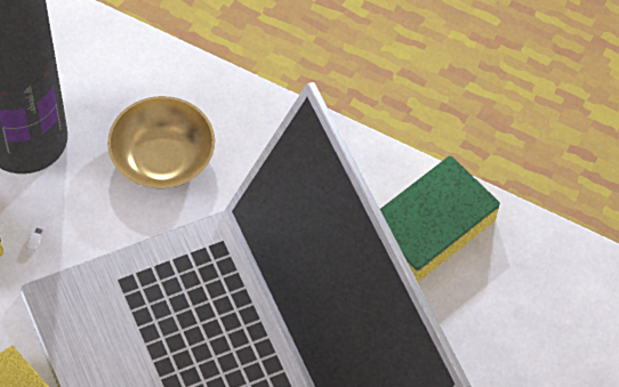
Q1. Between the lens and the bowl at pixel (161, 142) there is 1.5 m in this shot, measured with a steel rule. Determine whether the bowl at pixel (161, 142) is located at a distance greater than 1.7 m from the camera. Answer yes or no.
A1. No

